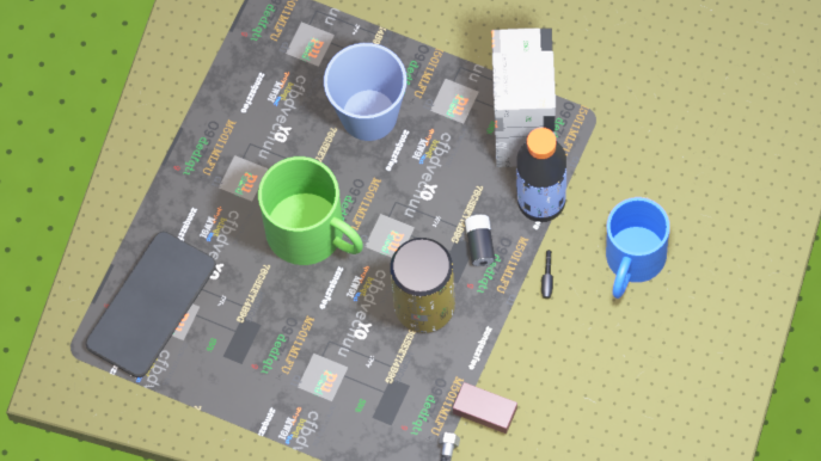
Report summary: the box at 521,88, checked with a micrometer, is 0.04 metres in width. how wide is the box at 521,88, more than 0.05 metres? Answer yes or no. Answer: No
